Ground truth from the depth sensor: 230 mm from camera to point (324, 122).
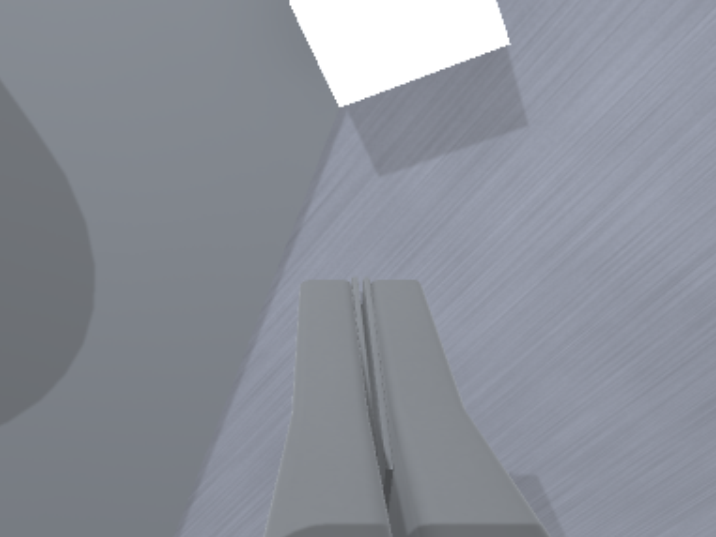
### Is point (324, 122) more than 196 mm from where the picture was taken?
Yes.

